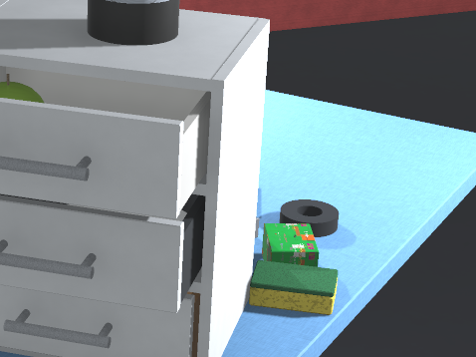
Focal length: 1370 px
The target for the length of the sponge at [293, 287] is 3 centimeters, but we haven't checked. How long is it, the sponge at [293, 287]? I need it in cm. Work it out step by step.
Depth ≈ 146.8 cm
Edge pixels: (251, 282), (335, 292)
Apparent span = sqrt((335 - 251)^2 + (292 - 282)^2) = 85 px
Real span = depth * apparent span / focal length = 146.8 * 85 / 1370 = 9.1 cm
